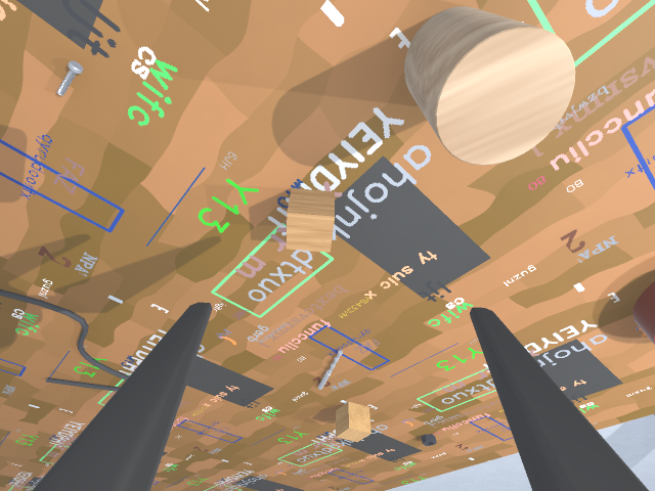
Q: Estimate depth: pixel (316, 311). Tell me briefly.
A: Maybe 282 millimeters.
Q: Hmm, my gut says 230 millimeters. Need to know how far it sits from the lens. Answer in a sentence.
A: Pixel (316, 311) sits about 282 millimeters away.
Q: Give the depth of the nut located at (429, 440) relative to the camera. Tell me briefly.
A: Looks like 435 millimeters.
